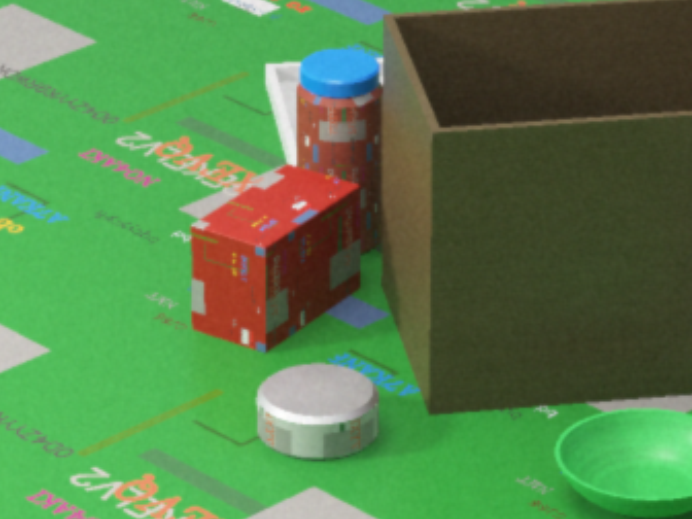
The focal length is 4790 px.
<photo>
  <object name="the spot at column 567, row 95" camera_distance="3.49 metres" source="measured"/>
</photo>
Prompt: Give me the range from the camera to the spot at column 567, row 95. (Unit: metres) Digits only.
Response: 3.49

